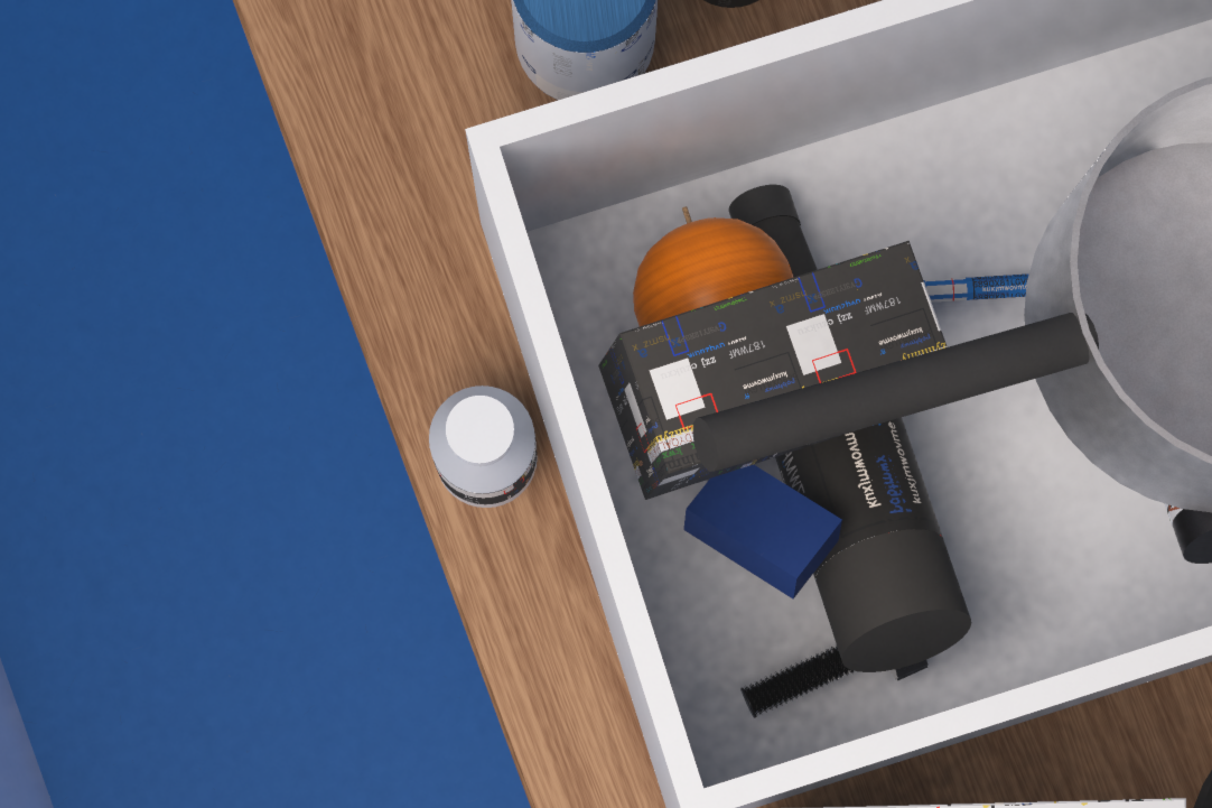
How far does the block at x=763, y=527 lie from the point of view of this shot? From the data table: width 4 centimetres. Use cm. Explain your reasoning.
Actual size: about 4.0 cm (given)
Edge pixels: (737, 562), (787, 485)
Apparent size = sqrt((787 - 737)^2 + (562 - 485)^2) = 92 px
Focal length: about 3870 px
Distance from the camera = focal length * actual size / apparent size = 3870 * 4.0 / 92 = 168.3 cm
